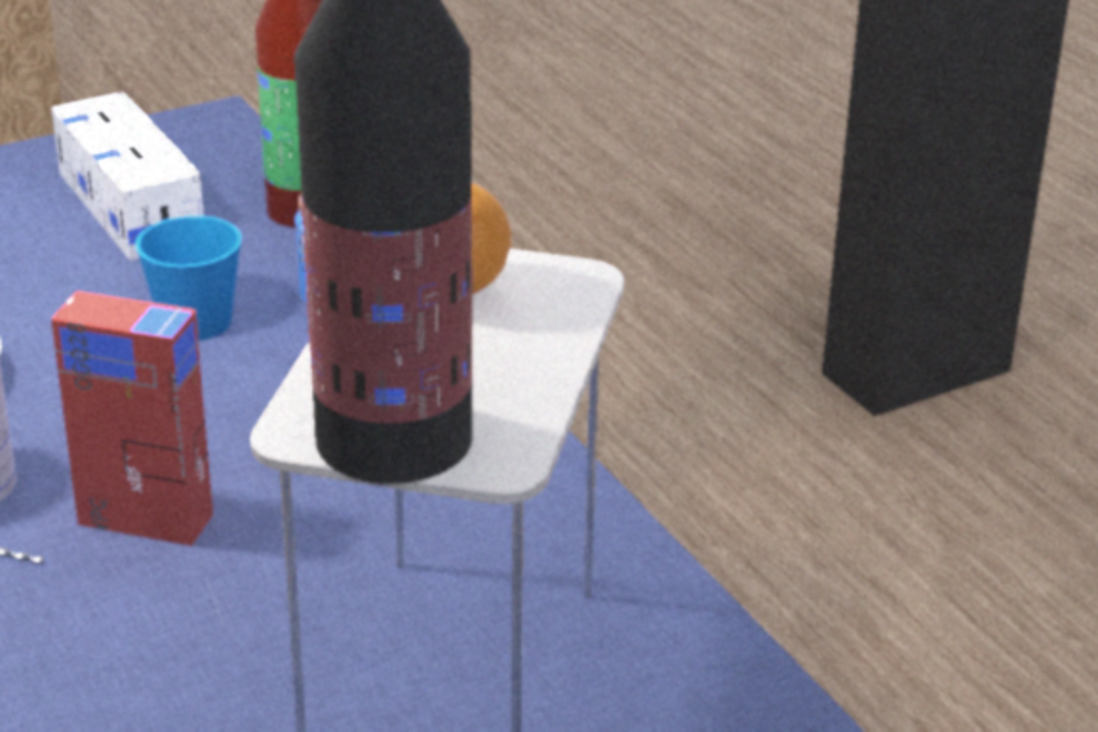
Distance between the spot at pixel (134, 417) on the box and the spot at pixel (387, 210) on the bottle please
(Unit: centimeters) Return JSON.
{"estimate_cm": 46.9}

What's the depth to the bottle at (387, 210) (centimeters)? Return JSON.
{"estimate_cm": 99}

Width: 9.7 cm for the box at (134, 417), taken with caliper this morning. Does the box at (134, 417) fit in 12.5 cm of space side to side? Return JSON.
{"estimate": true}

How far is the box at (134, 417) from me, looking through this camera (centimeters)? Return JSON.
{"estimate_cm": 138.3}

